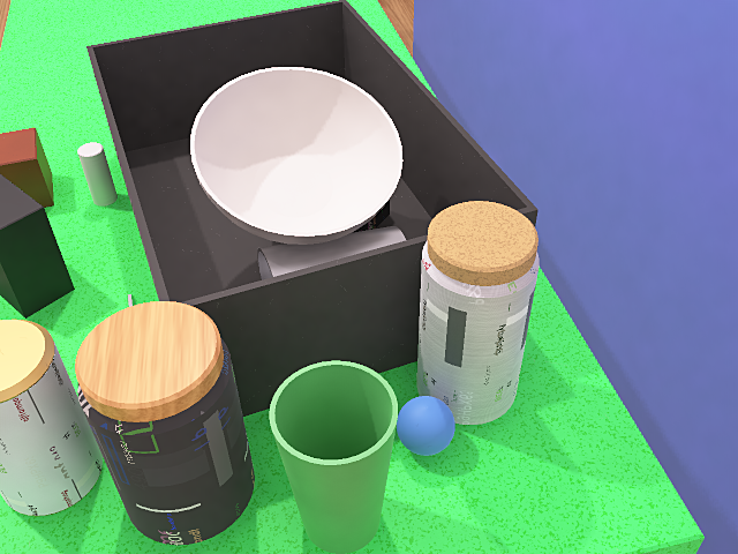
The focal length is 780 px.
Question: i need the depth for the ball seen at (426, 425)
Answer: 51 centimetres.

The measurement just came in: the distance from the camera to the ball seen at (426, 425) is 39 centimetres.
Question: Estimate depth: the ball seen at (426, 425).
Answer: 39 centimetres.

